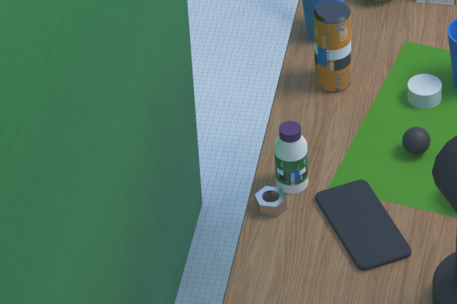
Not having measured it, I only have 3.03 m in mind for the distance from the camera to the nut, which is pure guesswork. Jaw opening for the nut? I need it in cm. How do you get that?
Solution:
Distance ≈ 269.6 cm
Edge pixels: (255, 201), (286, 201)
Size in pixels = 286 - 255 = 31 px
Focal length ≈ 2000 px
Real size = distance × size in pixels / focal length = 269.6 × 31 / 2000 = 4.2 cm
